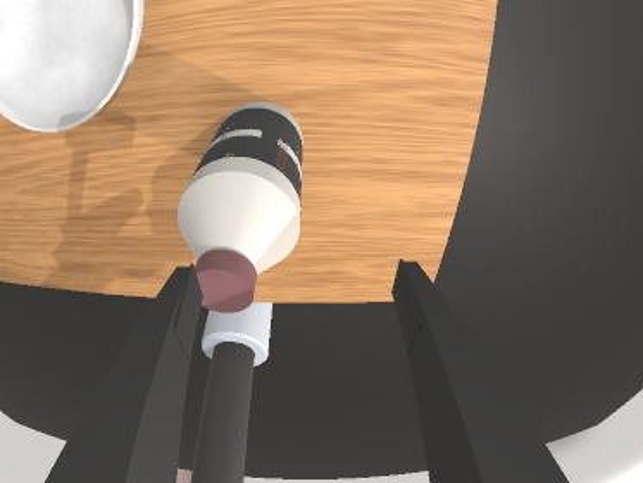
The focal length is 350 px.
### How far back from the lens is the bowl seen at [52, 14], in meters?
0.181 m

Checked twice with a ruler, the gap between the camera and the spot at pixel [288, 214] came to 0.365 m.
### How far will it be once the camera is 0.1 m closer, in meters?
0.265 m

